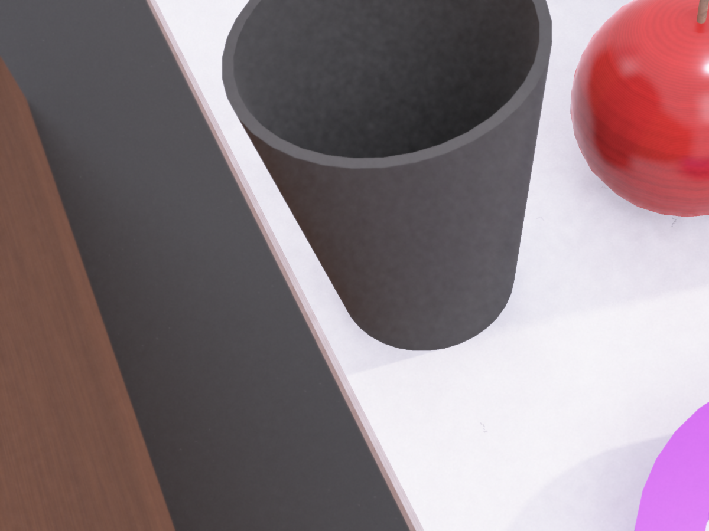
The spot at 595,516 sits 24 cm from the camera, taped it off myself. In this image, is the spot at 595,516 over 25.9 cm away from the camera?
No.

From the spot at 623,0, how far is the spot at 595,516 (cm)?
Straight line: 17.6 cm.

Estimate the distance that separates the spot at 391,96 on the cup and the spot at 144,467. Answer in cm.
85 cm

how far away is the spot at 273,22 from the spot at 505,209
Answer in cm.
6.8 cm

